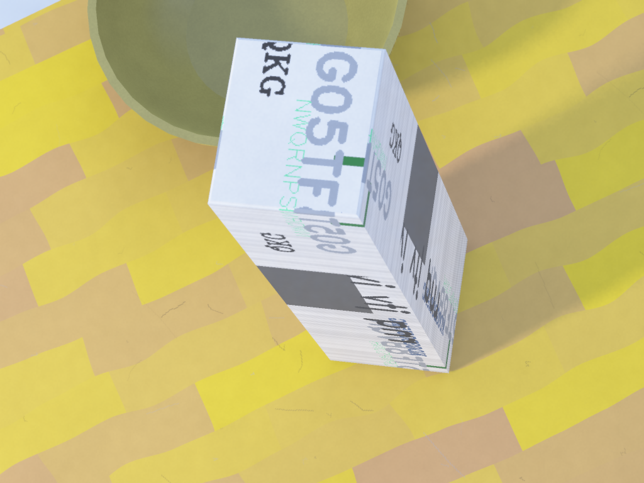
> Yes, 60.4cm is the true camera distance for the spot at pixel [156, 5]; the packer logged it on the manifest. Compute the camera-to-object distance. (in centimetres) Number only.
60.4
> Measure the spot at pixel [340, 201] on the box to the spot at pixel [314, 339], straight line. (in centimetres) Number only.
11.9
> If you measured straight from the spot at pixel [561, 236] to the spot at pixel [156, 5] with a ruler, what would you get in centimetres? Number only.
13
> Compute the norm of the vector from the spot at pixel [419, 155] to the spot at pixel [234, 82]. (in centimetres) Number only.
6.3
